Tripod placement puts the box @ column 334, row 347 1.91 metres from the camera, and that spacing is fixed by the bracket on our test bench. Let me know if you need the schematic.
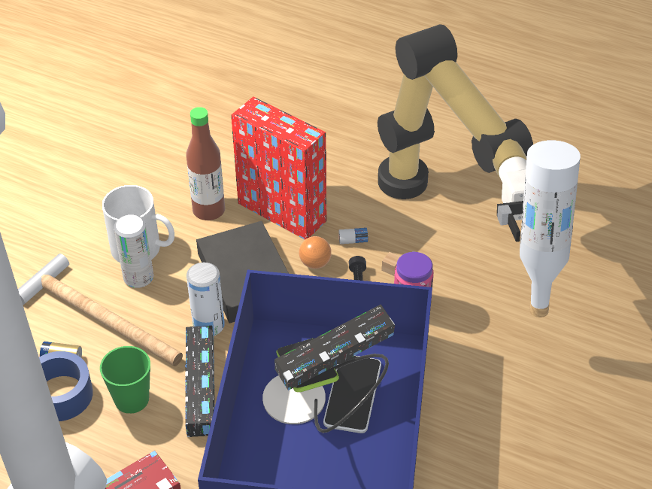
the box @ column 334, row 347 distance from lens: 1.91 metres
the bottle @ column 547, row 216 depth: 1.82 metres
